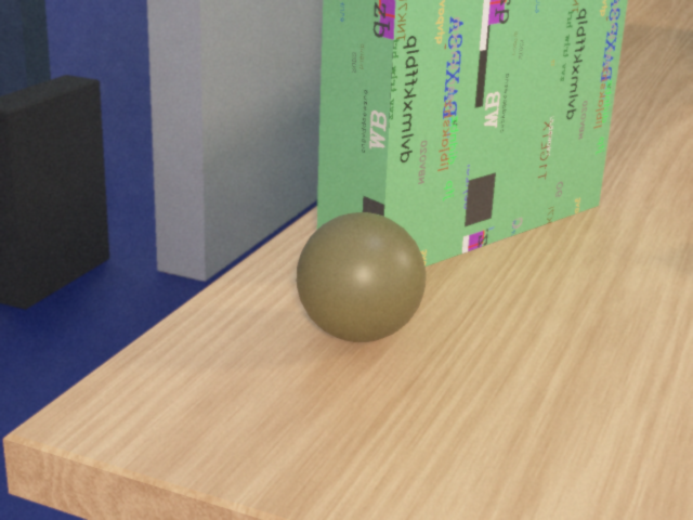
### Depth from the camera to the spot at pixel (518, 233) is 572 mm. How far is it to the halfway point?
It works out to 286 mm.

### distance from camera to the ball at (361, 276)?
That's 423 mm.

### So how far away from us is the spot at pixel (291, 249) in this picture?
The camera is 543 mm from the spot at pixel (291, 249).

